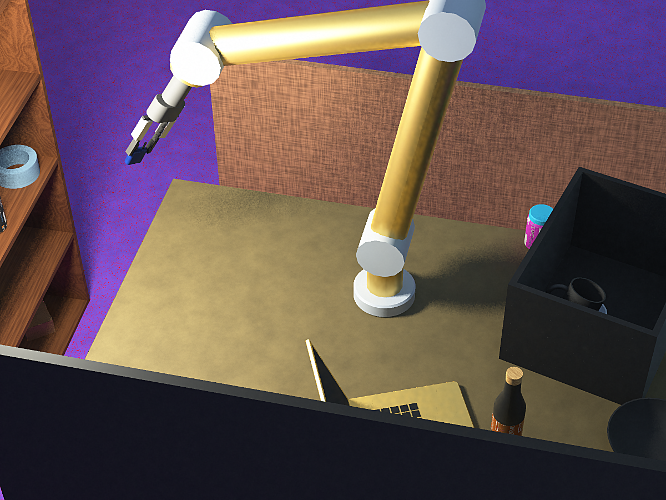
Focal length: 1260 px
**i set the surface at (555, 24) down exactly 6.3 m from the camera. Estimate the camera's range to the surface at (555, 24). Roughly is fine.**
In camera coordinates, the surface at (555, 24) has a depth of 6.3 m.

